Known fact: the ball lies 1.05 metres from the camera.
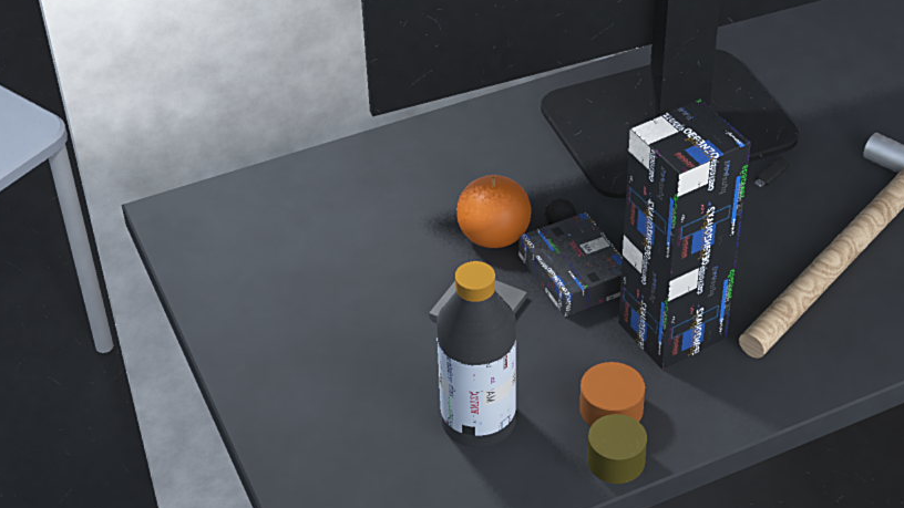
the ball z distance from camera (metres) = 1.05
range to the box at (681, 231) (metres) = 0.9
